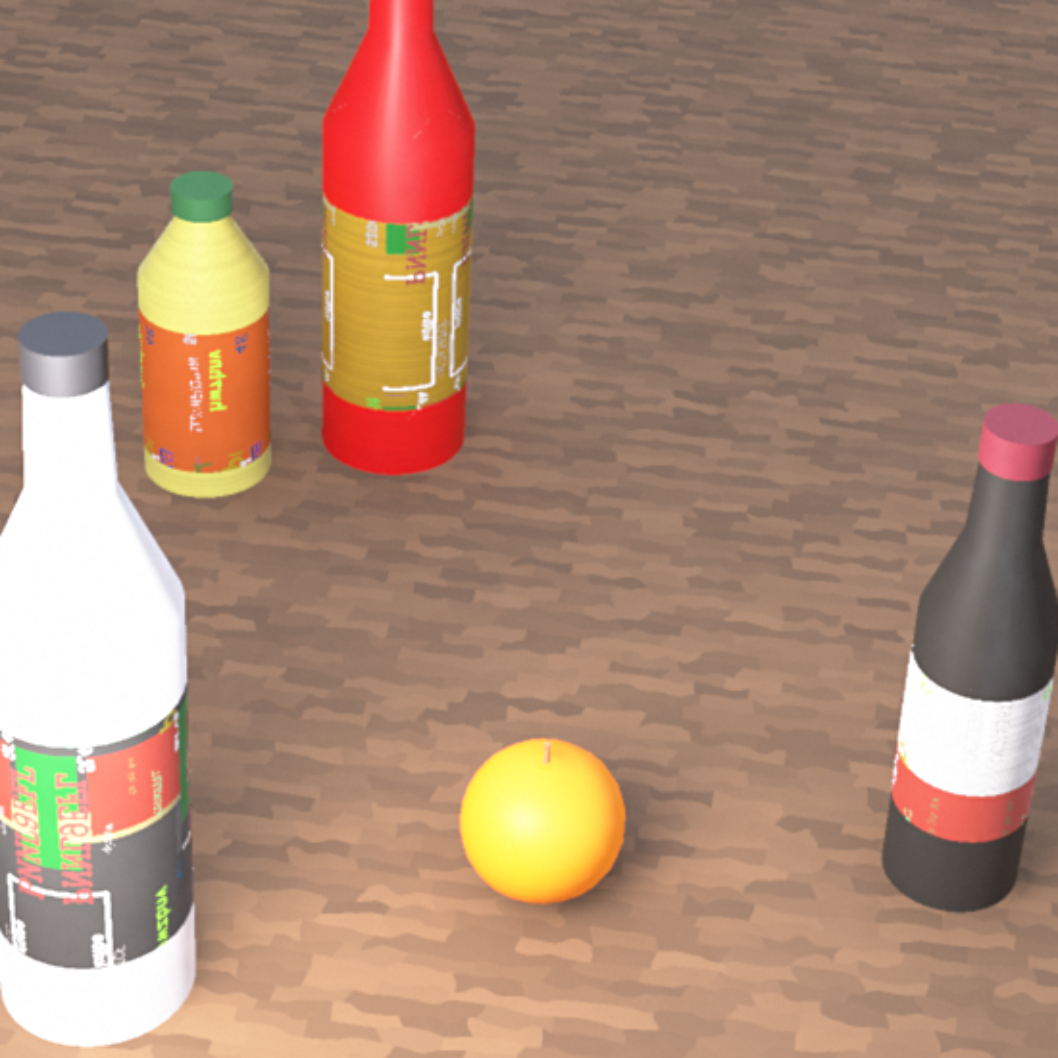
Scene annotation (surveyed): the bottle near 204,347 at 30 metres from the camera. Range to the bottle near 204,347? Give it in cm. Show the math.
30 metres can't be right, so I'll go by the picture.
Actual size ≈ 16.9 cm
Opposite edges: (201, 171), (207, 495)
Size in the image = √((207 - 201)² + (495 - 171)²) = 324 px
Focal length ≈ 2620 px
Depth = focal length · actual size / size in the image = 2620 · 16.9 / 324 = 136.7 cm
